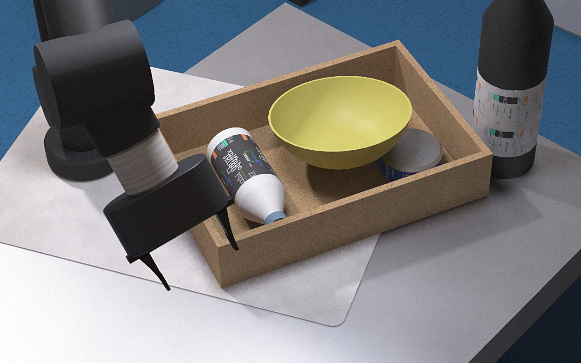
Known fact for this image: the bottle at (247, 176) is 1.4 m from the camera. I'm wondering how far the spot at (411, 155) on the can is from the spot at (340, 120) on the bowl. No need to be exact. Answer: approx. 0.1 m
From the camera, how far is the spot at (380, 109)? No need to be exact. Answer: approx. 1.5 m
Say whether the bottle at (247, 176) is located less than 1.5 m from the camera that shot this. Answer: yes
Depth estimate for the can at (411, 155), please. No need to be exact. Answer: approx. 1.5 m
